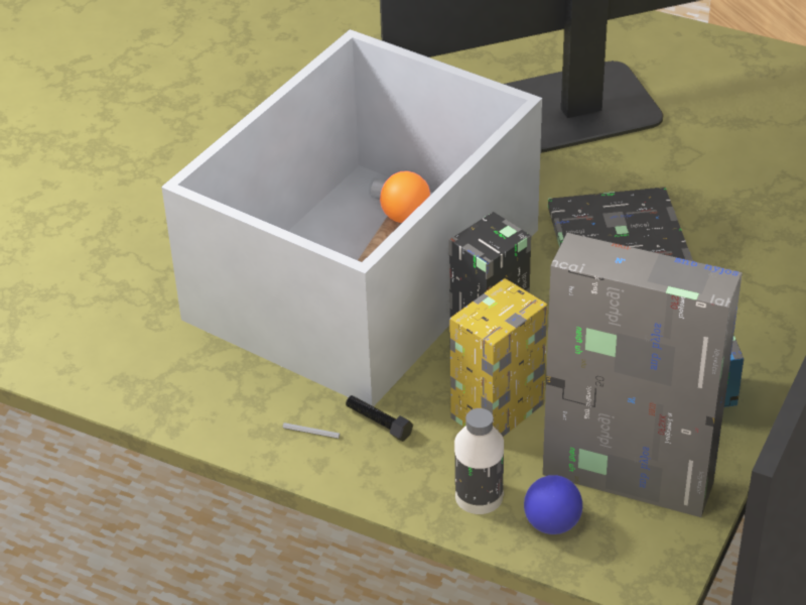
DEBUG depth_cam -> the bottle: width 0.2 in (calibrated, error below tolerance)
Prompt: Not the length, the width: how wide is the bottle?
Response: About 0.2 feet, going by the photo. Is 0.2 in a typo?

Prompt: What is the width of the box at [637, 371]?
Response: 0.6 feet.

